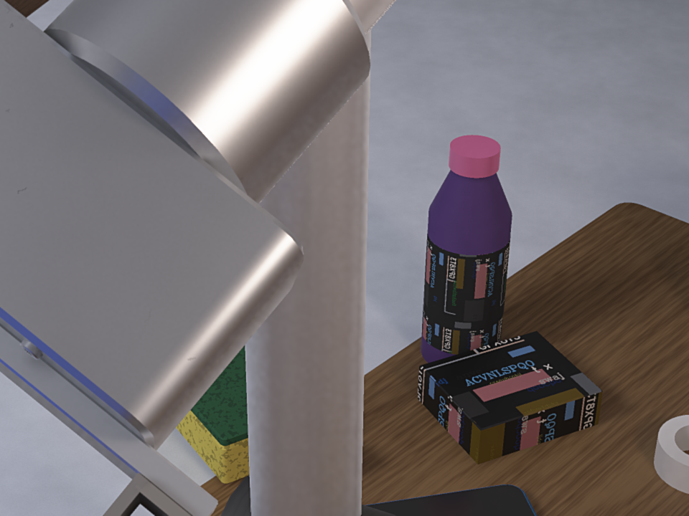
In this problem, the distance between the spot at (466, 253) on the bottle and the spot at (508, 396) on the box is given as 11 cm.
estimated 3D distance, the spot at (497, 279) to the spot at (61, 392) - 76 cm
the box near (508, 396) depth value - 106 cm
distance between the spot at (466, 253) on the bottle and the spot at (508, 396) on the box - 11 cm
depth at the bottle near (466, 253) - 108 cm
